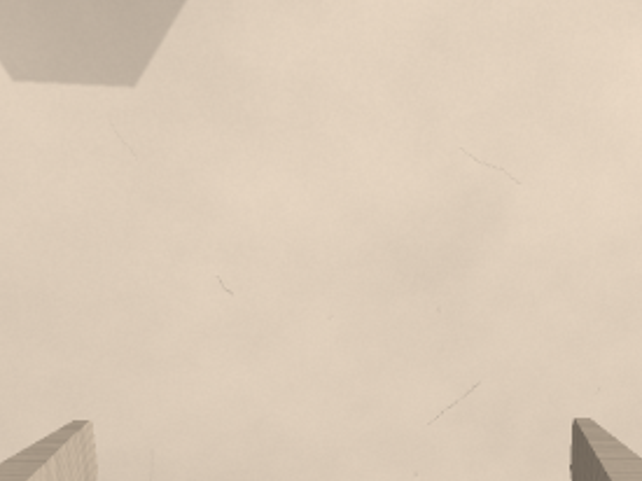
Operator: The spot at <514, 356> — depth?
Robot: 221 mm.
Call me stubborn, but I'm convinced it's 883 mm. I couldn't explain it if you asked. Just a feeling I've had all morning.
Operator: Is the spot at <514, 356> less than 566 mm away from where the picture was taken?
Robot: Yes.
